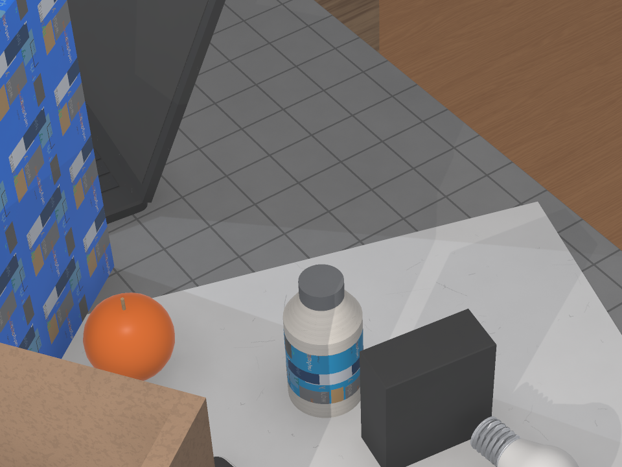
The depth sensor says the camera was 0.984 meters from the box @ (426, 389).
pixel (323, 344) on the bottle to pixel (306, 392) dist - 0.053 meters
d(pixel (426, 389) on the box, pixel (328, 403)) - 0.093 meters
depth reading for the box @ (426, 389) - 0.984 meters
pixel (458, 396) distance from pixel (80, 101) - 0.324 meters
